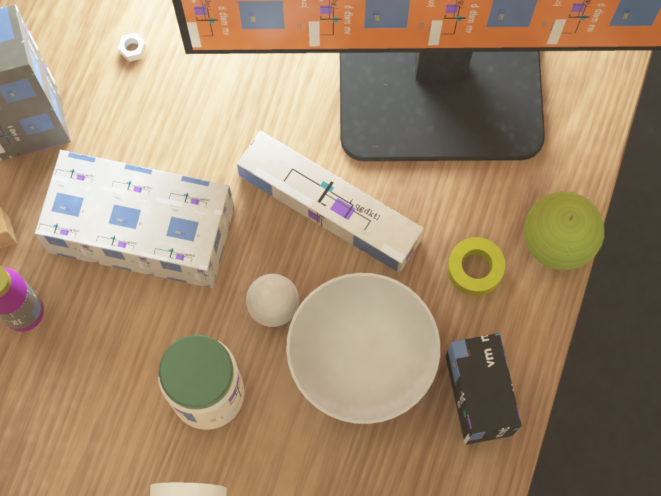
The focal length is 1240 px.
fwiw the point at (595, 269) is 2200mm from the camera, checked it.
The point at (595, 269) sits 2200mm from the camera.
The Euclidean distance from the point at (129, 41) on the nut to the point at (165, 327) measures 332mm.
